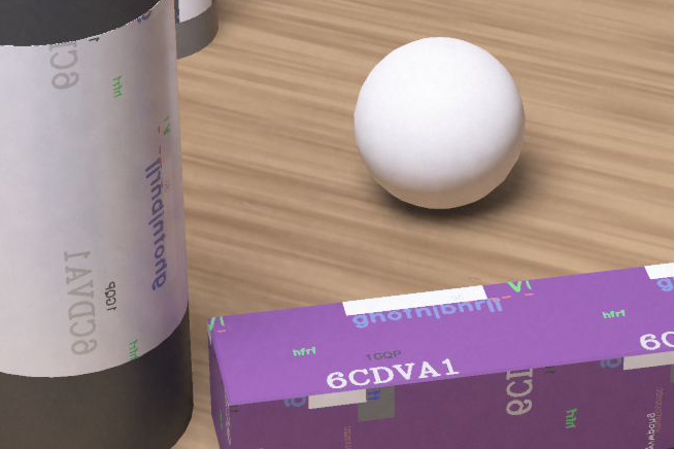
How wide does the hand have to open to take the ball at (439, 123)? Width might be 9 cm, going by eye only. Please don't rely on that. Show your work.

Distance from the camera ≈ 101.8 cm
Endpoints: (355, 123), (525, 123)
Apparent size = 525 − 355 = 170 px
Focal length ≈ 3110 px
Real size = distance from the camera × apparent size / focal length = 101.8 × 170 / 3110 = 5.6 cm
